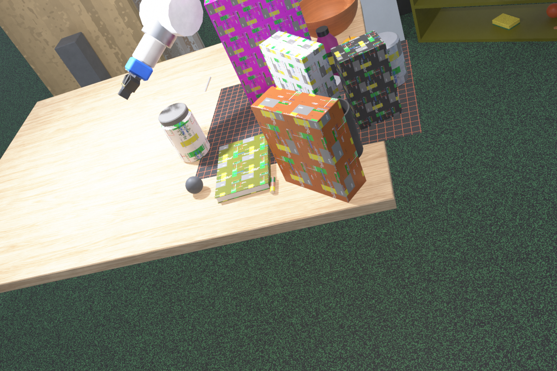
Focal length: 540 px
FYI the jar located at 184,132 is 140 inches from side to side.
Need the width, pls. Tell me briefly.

I think there's been a mix-up: it looks like 3 inches, not 140 inches.

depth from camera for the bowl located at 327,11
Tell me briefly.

The depth is 61.7 inches.

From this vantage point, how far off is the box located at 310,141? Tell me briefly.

Around 37.4 inches.

